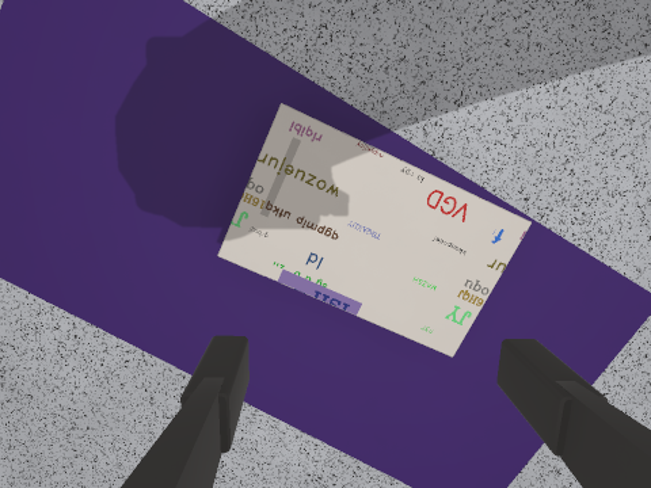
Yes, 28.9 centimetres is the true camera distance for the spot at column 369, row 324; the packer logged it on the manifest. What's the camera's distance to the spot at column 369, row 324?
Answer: 28.9 centimetres.
